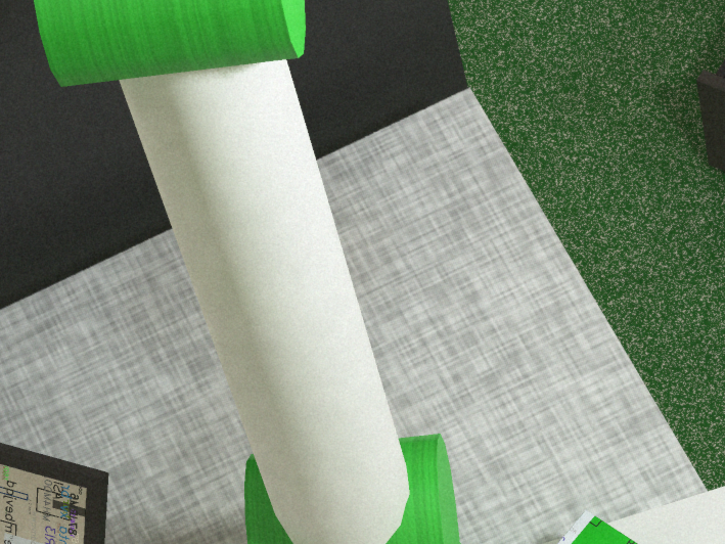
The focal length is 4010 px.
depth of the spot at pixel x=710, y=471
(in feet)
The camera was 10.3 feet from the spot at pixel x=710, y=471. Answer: 10.3 feet
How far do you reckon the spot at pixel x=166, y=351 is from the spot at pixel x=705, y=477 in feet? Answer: approx. 3.1 feet
